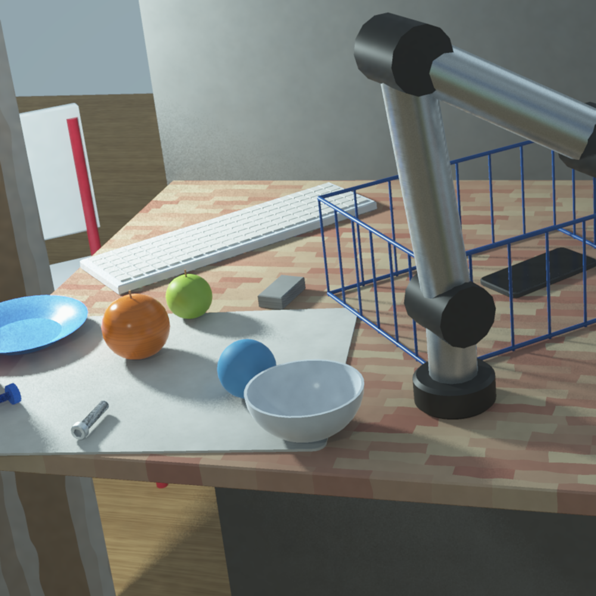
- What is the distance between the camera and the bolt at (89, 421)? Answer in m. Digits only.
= 1.41
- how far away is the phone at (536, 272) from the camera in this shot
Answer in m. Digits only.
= 1.67
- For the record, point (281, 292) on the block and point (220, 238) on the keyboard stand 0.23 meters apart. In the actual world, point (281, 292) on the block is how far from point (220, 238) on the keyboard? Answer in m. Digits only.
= 0.23
